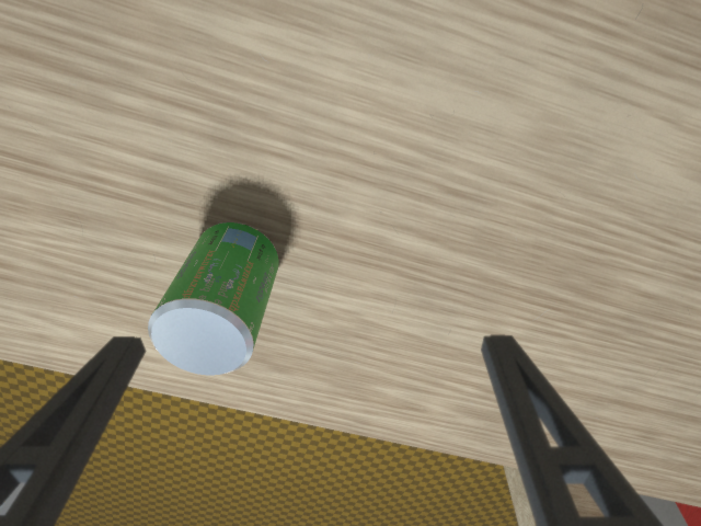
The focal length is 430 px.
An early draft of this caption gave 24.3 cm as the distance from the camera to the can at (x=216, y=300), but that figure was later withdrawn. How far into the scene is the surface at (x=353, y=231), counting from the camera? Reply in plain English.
37.3 cm, roughly.
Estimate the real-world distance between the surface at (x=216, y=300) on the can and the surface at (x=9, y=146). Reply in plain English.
That's roughly 22.1 cm.
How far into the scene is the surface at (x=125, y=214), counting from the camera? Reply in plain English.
37.3 cm.
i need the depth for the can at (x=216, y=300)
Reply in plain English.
The depth is 28.9 cm.
